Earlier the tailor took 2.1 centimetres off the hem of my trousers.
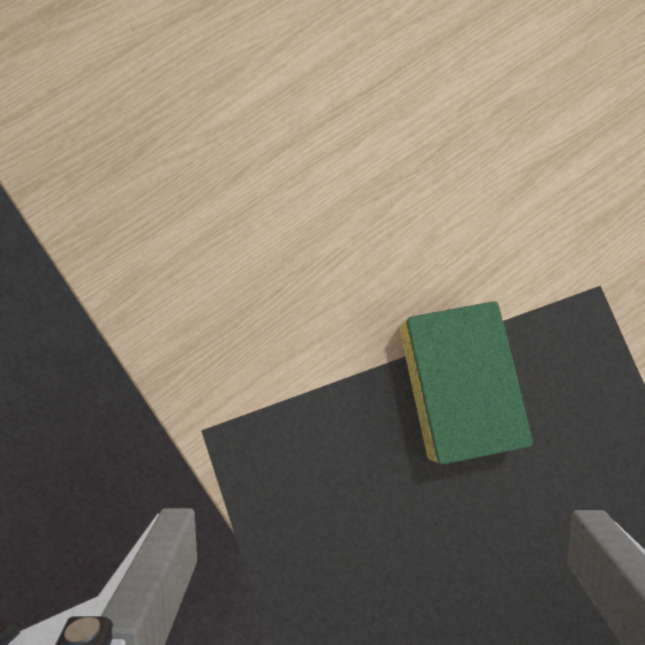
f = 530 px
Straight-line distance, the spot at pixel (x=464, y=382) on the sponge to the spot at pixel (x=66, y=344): 108.6 centimetres.
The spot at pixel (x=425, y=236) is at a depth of 42.8 centimetres.
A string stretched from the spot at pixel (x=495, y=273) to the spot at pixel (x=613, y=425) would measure 14.7 centimetres.
